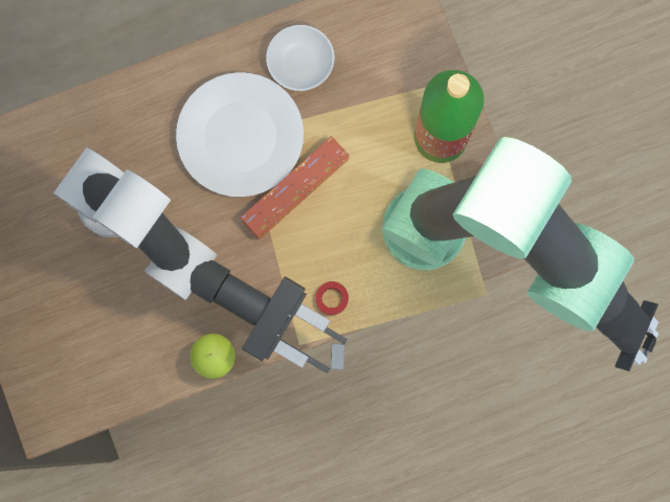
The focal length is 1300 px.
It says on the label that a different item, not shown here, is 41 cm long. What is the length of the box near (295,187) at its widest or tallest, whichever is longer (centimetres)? Approximately 20 cm.
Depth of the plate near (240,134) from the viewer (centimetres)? Approximately 211 cm.
